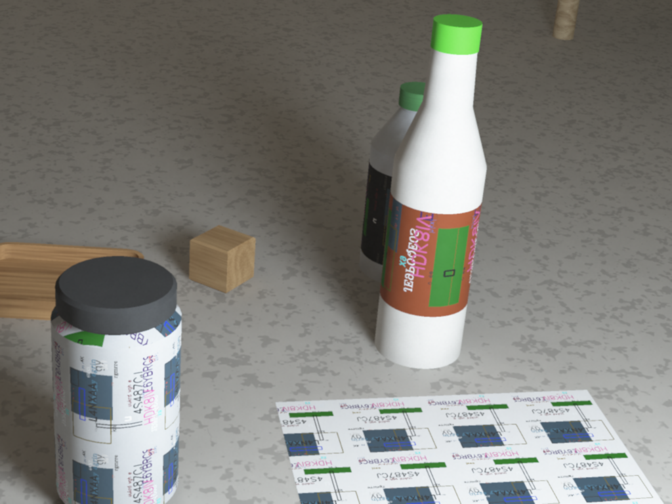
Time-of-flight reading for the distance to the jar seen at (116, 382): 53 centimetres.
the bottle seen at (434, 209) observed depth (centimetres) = 67
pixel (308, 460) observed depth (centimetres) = 63
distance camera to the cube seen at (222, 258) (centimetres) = 77
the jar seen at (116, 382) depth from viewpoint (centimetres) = 53
